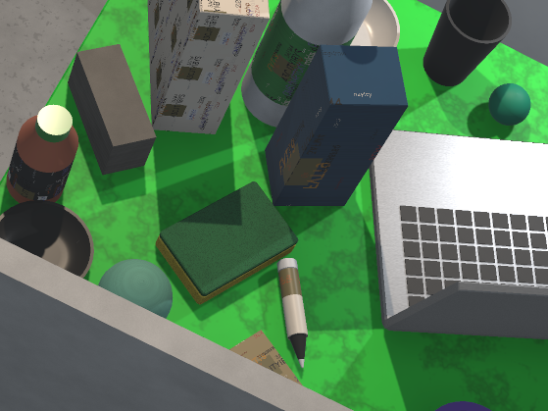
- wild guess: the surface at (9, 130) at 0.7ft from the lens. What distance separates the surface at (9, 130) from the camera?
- Roughly 8.5ft.
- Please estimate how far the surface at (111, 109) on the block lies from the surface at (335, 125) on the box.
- Roughly 0.7ft.
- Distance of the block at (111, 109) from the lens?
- Roughly 5.3ft.
